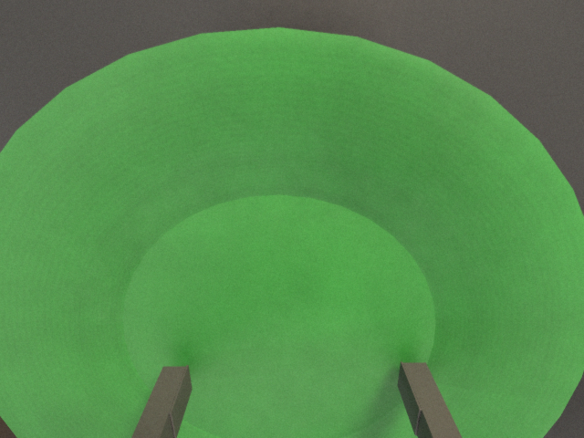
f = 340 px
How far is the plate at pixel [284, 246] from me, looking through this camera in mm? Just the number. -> 102
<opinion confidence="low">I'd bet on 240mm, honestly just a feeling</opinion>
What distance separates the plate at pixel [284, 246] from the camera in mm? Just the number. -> 102
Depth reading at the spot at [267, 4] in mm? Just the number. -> 82
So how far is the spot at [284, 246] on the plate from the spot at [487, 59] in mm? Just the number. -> 72
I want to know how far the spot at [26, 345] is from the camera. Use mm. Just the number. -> 104
